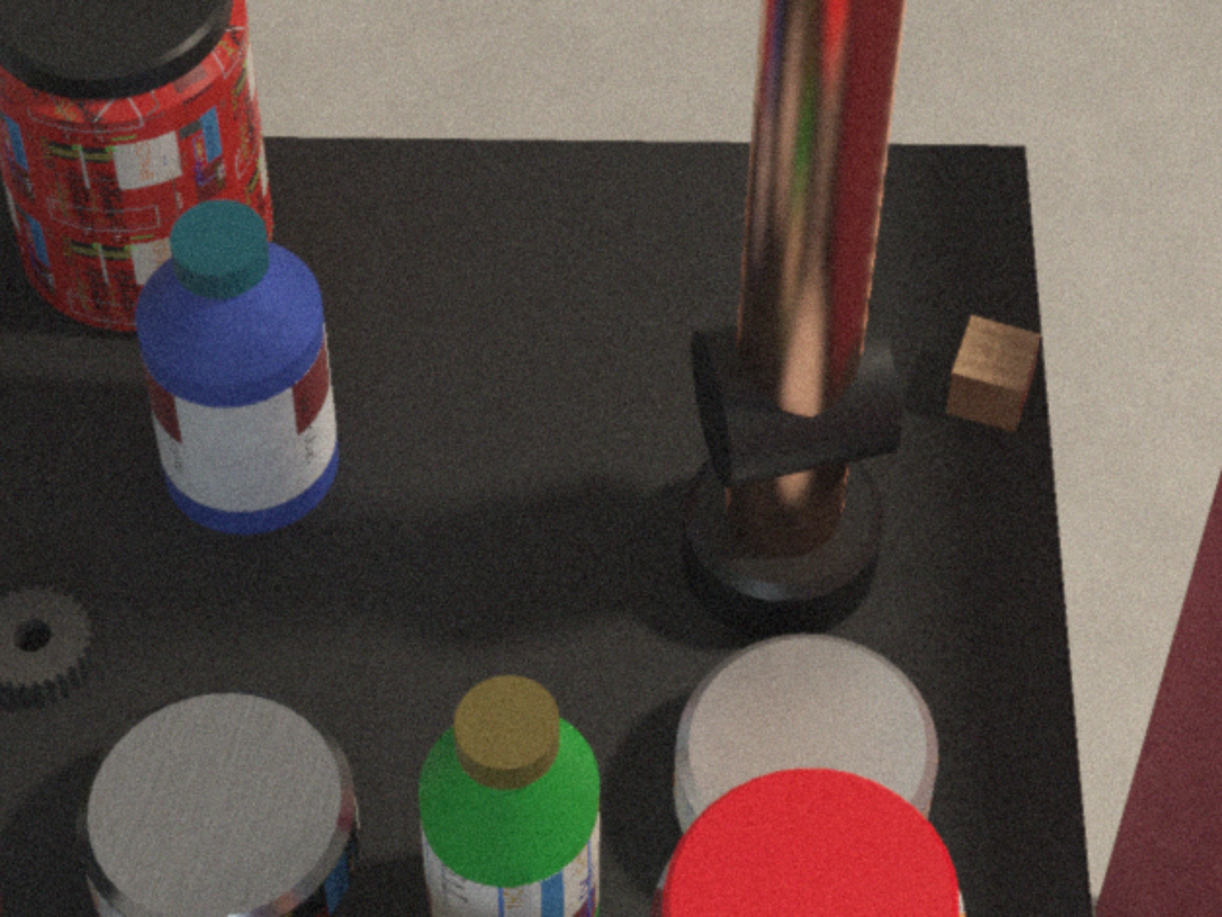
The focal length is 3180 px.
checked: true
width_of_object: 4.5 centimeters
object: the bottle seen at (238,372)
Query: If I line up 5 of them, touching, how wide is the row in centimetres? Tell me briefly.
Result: That comes to 22.5 centimeters.
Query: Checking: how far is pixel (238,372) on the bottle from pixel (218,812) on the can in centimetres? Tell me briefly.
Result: I get 10.8 centimeters.
